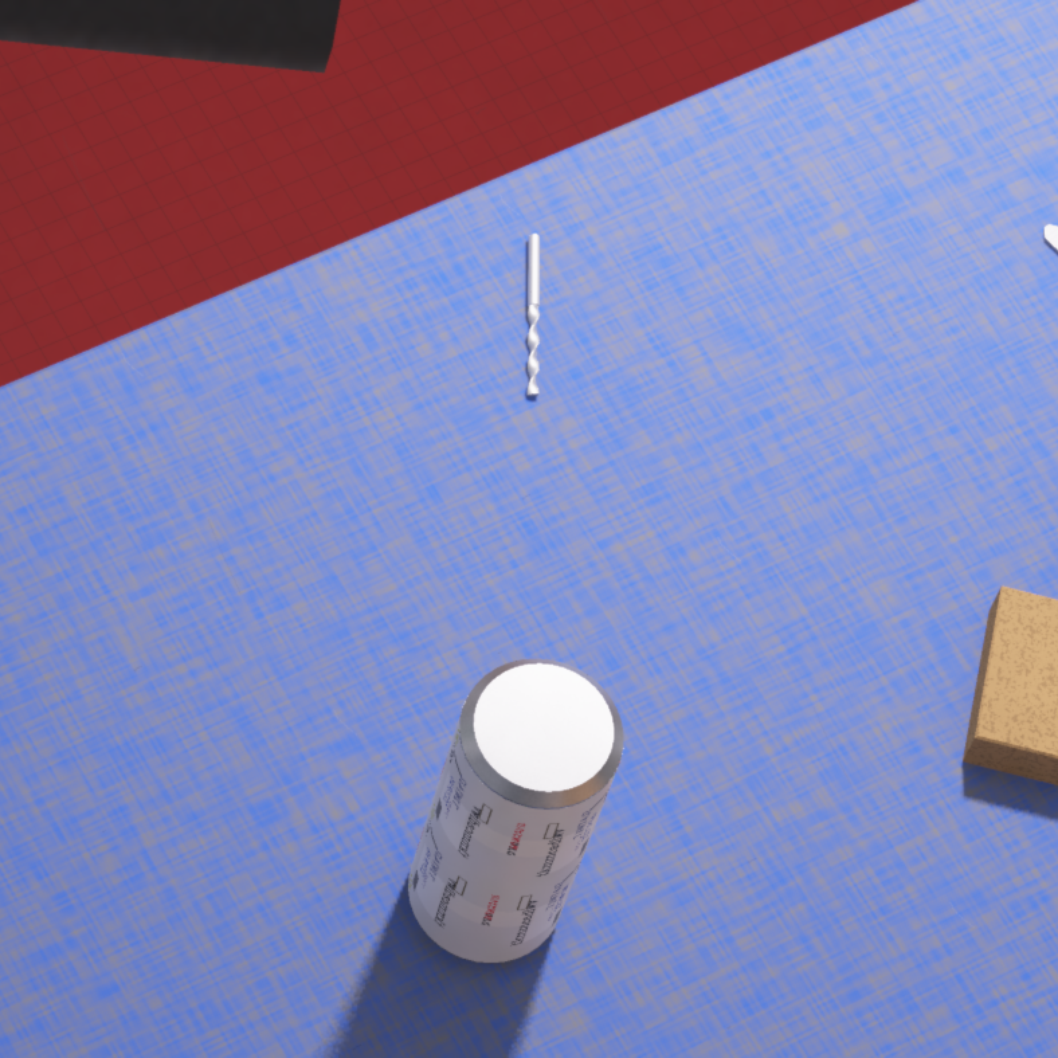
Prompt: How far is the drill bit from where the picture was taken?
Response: 1.92 metres or so.

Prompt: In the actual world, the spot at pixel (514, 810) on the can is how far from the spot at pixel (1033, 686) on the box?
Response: Straight line: 0.25 metres.

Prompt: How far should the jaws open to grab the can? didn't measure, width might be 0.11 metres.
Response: Close to 0.05 metres.

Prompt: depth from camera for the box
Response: It's about 1.85 metres away.

